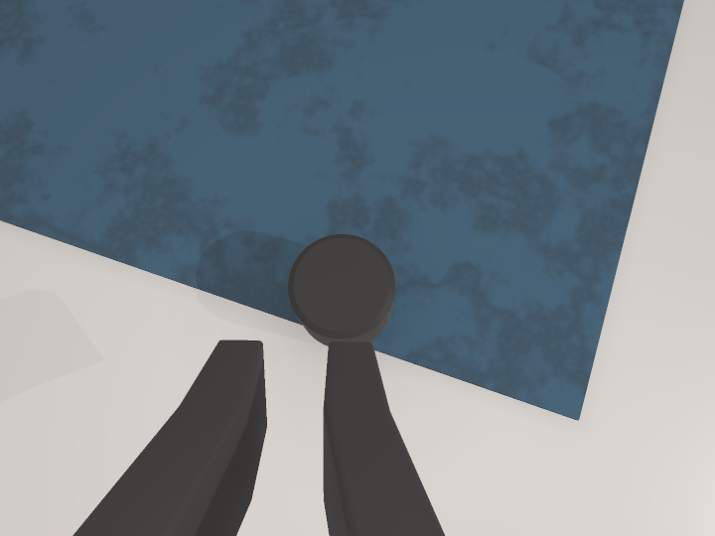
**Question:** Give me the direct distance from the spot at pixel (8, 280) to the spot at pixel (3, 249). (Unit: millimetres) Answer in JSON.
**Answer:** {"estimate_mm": 10}

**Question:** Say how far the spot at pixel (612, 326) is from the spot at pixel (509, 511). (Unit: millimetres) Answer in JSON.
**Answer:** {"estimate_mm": 57}

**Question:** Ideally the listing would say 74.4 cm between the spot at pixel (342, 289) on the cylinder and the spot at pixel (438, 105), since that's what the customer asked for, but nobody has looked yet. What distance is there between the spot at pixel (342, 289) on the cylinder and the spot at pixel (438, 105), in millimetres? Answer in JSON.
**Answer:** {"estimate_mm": 71}

